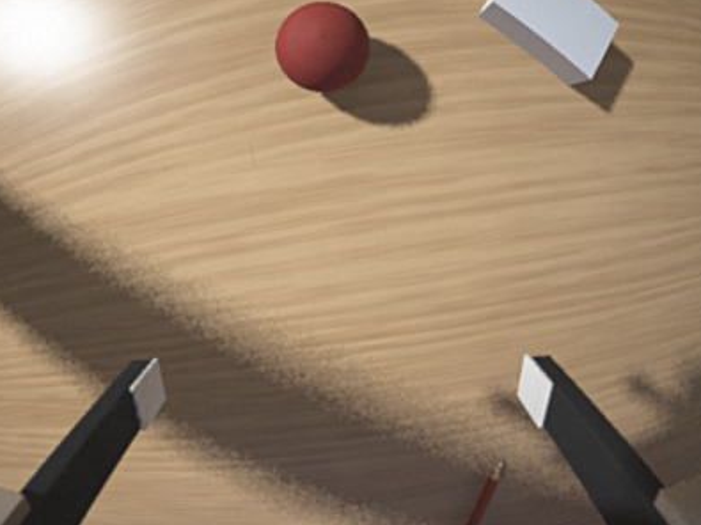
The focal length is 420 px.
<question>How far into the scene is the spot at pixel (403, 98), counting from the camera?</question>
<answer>I'd estimate 20.1 cm.</answer>
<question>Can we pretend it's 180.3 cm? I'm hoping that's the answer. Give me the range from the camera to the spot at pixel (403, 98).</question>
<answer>Looks like 20.1 cm.</answer>
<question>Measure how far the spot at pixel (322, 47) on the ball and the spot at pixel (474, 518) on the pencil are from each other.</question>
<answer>It's about 30.6 cm.</answer>
